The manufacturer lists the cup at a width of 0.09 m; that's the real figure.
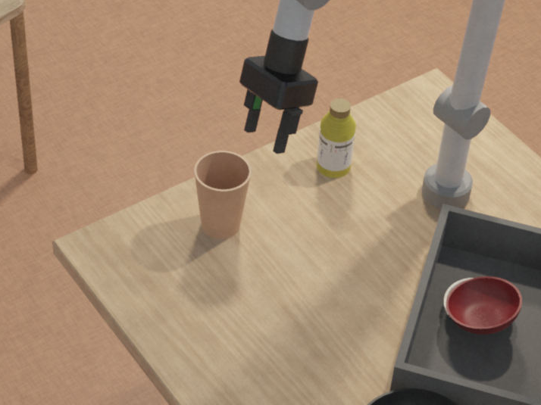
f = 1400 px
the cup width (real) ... 0.09 m.
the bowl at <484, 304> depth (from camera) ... 2.44 m.
